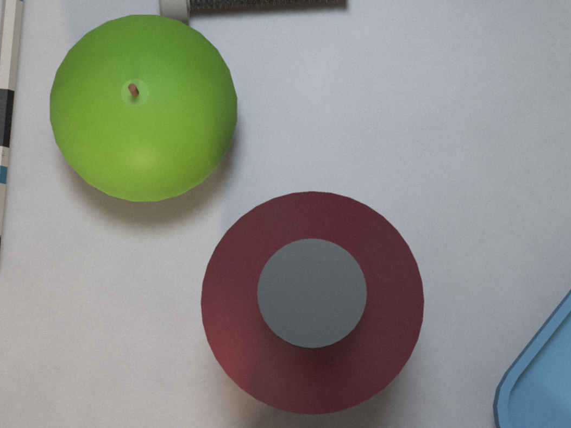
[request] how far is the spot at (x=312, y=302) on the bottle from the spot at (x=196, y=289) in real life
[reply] 14.4 centimetres.
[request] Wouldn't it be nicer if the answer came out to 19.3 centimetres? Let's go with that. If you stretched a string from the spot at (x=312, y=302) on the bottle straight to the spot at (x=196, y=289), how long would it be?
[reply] 14.4 centimetres.
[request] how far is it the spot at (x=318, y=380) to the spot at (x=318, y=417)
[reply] 10.9 centimetres.
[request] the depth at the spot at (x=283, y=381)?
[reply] 51.2 centimetres.
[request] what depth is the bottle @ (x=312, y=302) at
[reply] 48.3 centimetres.
